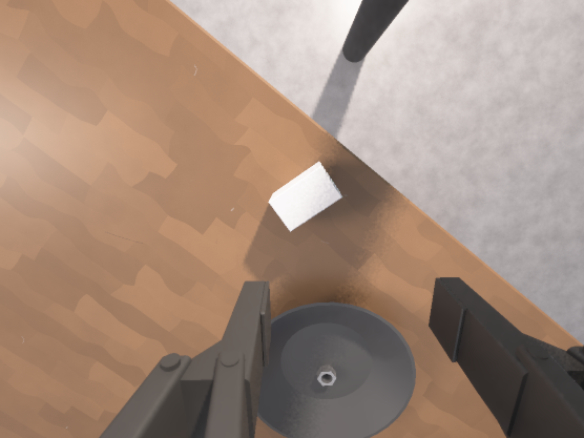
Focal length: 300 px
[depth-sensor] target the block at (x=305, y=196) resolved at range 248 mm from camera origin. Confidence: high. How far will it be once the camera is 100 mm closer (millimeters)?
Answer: 148 mm
